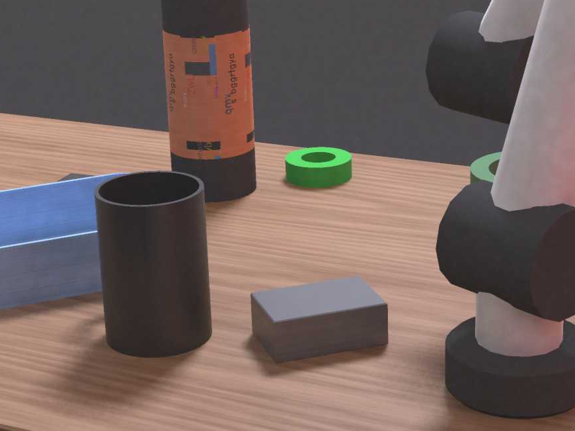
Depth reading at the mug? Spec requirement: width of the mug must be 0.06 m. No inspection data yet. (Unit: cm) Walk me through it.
Physical span ≈ 7.3 cm
Edges: (100, 268), (208, 260)
Span in pixels = √((208 - 100)² + (268 - 260)²) = 108 px
Focal length ≈ 1490 px
Distance = focal length × physical span / span in pixels = 1490 × 7.3 / 108 = 100.7 cm
